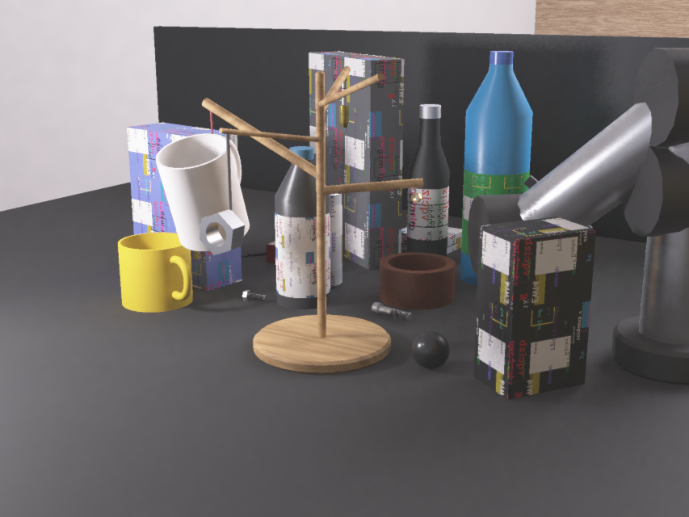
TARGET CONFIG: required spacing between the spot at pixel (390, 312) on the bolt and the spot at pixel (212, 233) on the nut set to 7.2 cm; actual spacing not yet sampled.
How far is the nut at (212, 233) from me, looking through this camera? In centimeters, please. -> Approx. 92.9 cm
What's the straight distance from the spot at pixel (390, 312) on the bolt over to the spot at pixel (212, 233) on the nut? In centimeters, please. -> Approx. 29.6 cm
